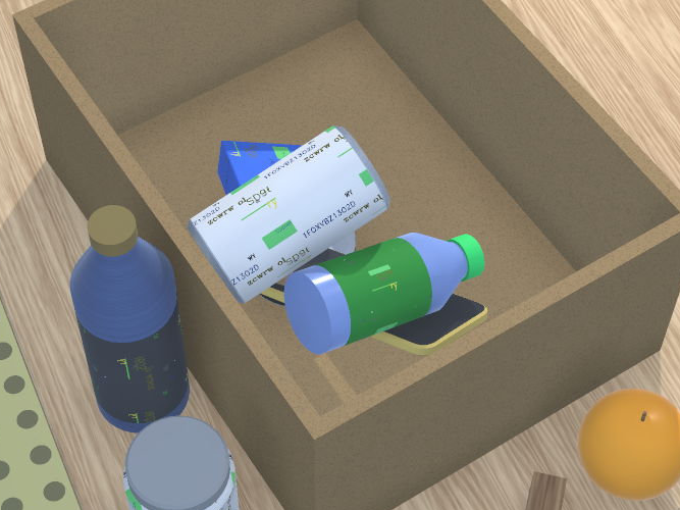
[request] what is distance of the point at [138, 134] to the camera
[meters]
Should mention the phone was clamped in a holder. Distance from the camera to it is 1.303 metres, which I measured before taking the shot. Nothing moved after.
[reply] 1.303 m
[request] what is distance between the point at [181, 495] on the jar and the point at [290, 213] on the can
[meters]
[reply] 0.19 m
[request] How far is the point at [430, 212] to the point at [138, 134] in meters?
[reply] 0.244 m
